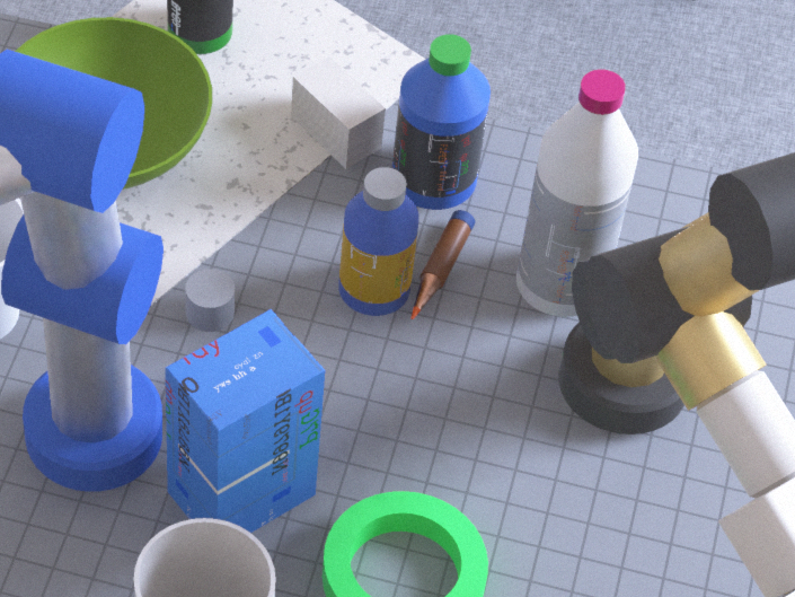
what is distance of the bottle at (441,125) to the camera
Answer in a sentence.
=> The bottle at (441,125) has a depth from the camera of 165 centimeters.
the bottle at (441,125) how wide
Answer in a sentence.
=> In reality, the bottle at (441,125) is 7 centimeters wide.
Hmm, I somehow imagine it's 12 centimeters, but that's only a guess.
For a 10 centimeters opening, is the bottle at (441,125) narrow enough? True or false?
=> true
